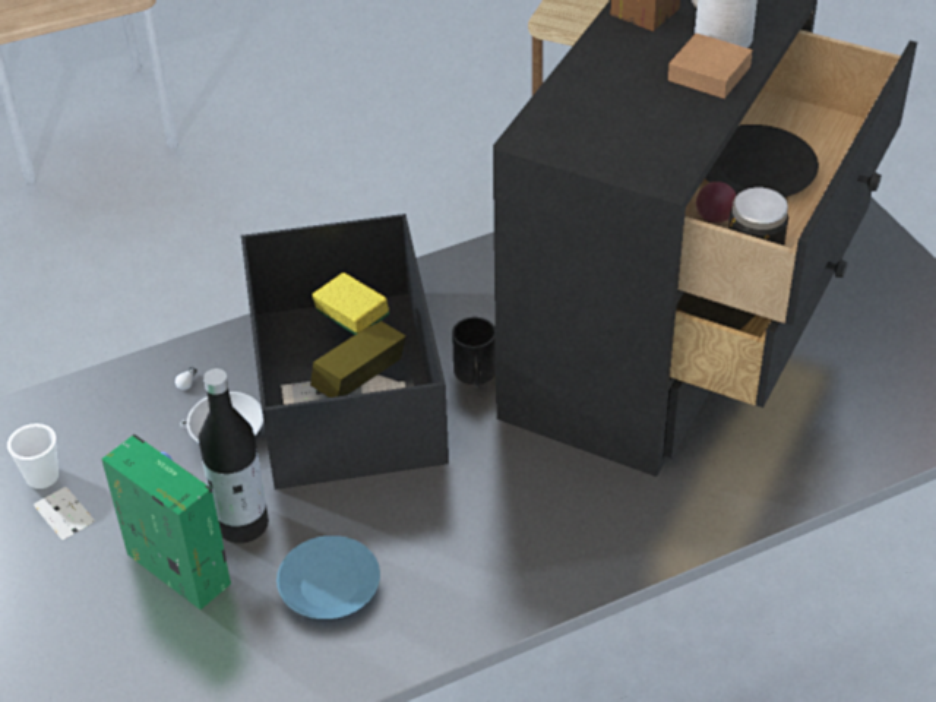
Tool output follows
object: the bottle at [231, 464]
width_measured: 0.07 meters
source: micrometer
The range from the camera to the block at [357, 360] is 2.28 meters.
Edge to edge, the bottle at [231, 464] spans 0.07 meters.
